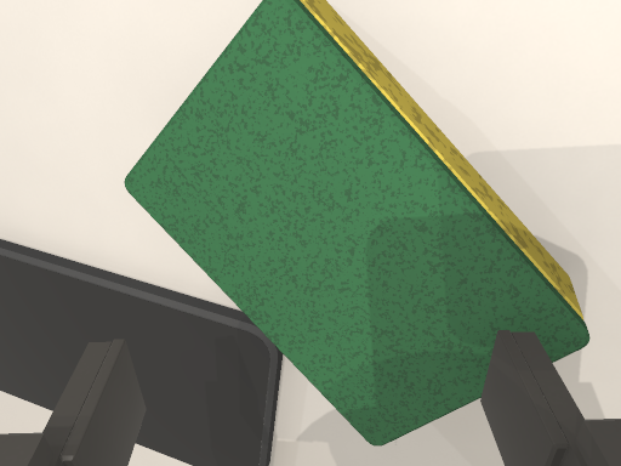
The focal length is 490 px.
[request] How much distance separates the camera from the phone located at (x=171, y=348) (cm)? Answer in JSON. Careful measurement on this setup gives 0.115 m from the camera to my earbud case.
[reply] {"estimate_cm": 16.7}
